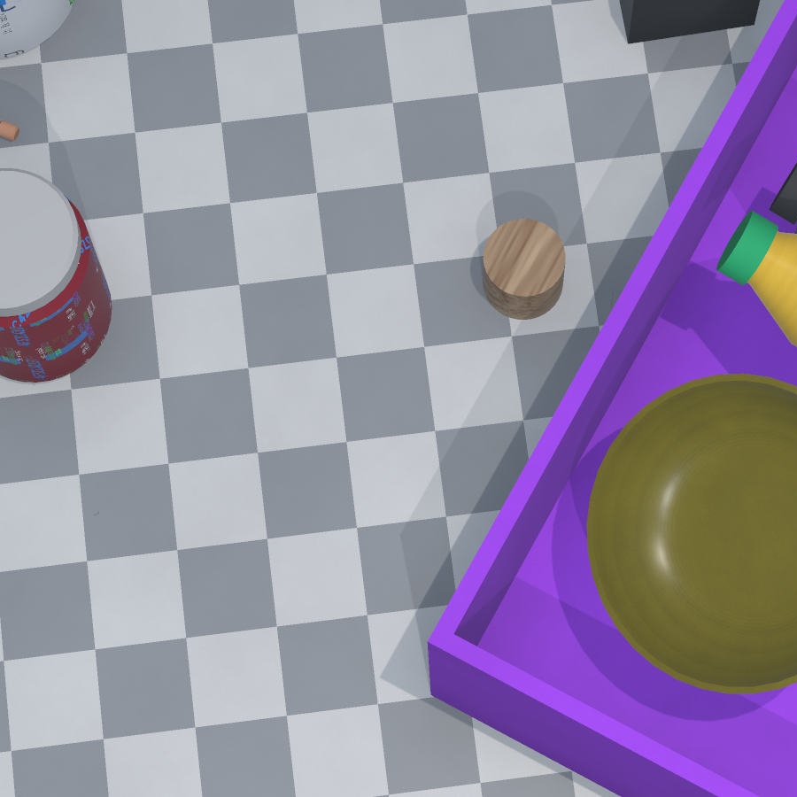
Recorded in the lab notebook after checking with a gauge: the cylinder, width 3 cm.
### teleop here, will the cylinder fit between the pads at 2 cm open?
No

